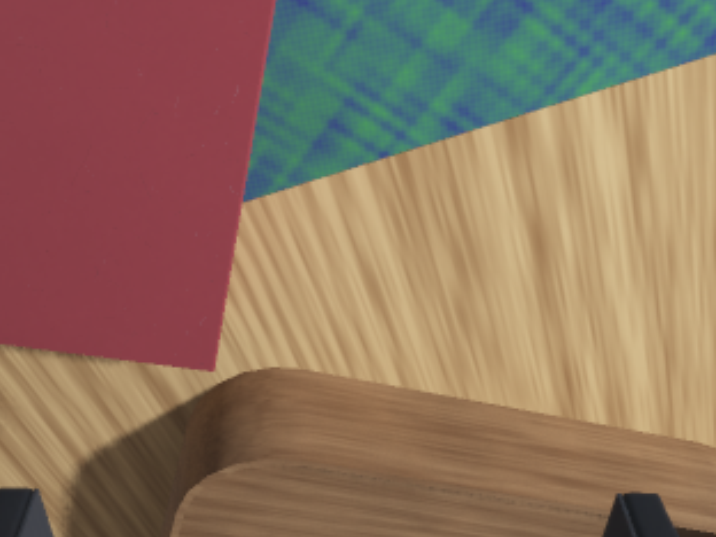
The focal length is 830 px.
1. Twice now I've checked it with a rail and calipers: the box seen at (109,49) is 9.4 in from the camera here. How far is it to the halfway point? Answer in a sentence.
That would be 4.7 in.
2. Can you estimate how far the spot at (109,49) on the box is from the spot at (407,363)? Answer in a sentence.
Measured point to point, the spot at (109,49) on the box and the spot at (407,363) are 7.7 in apart.
